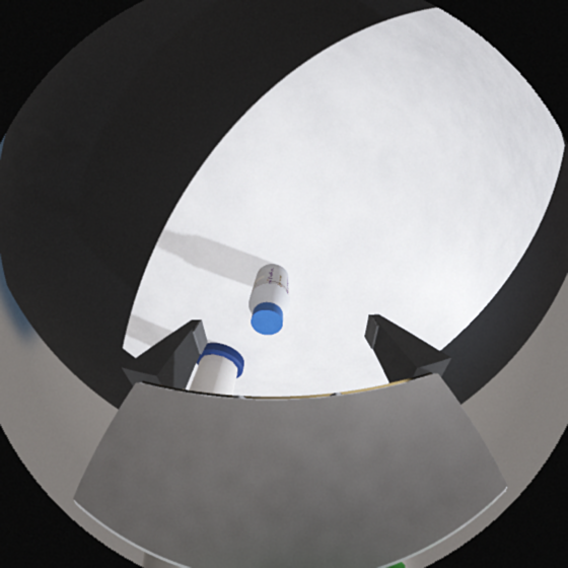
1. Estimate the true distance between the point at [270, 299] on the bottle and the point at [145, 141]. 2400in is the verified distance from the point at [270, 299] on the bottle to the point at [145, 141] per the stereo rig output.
That 2400in doesn't fit this picture. I'd estimate 41.3in.
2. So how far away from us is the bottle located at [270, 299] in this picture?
7.2in.
